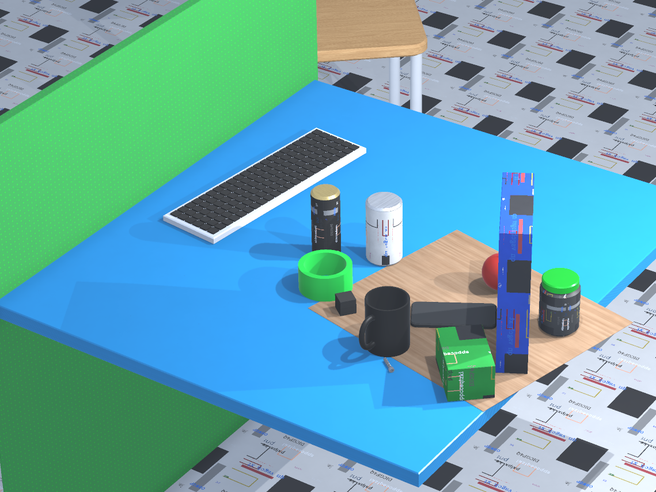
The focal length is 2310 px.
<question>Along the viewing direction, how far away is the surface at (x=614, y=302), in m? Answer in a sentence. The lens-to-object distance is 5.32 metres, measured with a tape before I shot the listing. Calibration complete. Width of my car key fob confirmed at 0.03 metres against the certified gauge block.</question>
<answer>In camera coordinates, the surface at (x=614, y=302) has a depth of 5.32 metres.</answer>
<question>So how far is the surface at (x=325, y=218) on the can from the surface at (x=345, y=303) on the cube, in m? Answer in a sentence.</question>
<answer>The 3D distance between the surface at (x=325, y=218) on the can and the surface at (x=345, y=303) on the cube comes to 0.19 metres.</answer>
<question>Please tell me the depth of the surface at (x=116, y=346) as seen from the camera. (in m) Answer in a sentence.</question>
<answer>The surface at (x=116, y=346) has a depth from the camera of 3.96 metres.</answer>
